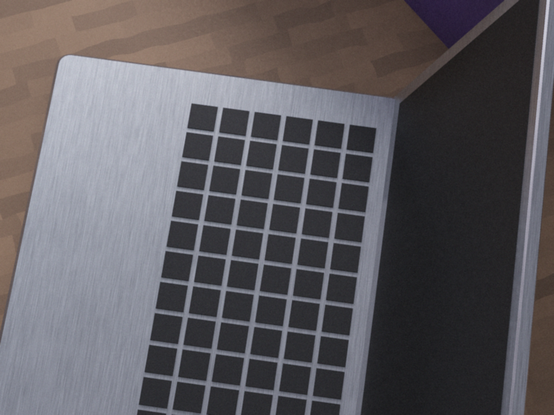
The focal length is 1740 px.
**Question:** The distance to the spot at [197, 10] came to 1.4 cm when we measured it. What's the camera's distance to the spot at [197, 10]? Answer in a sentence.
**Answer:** That 1.4 cm doesn't fit this picture. I'd estimate 107.6 cm.

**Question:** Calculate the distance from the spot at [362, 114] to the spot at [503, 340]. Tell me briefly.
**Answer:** Roughly 26.1 cm.

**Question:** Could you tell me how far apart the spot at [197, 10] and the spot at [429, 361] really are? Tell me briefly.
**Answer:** Roughly 30.2 cm.

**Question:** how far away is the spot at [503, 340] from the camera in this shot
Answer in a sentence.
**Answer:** The spot at [503, 340] sits about 81.2 cm away.

